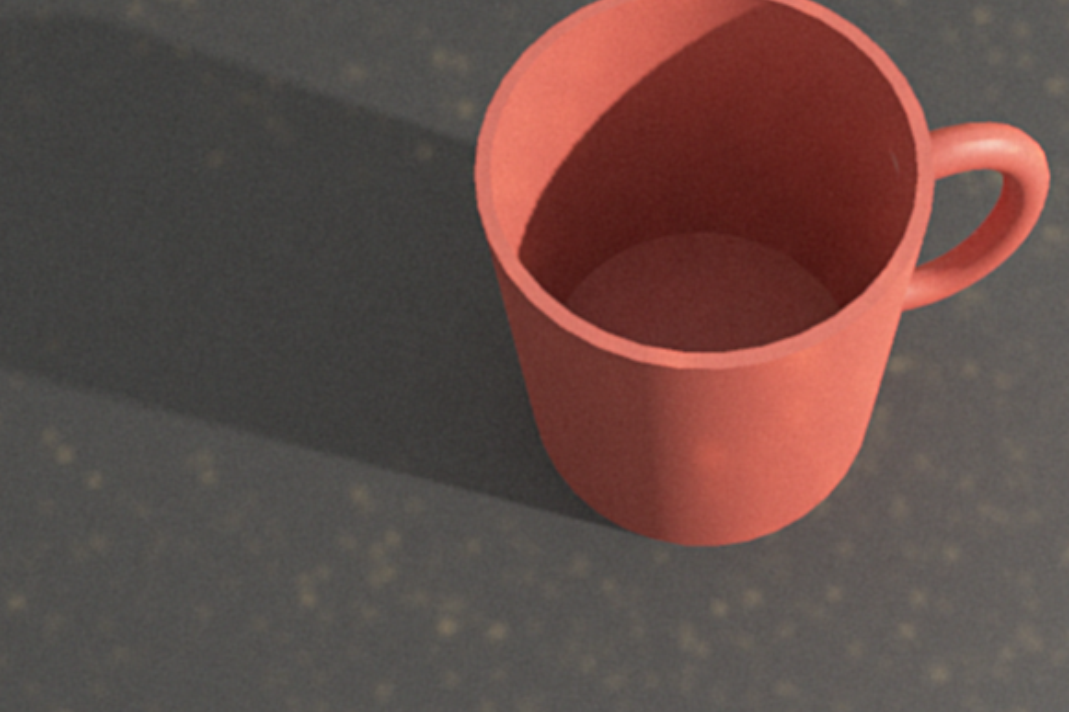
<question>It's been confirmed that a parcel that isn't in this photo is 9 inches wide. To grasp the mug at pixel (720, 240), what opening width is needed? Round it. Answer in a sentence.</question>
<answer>The true width of the mug at pixel (720, 240) is 4 inches.</answer>
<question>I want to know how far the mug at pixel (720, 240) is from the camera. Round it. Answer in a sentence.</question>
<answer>Seen from the camera, the mug at pixel (720, 240) lies at a depth of 15 inches.</answer>
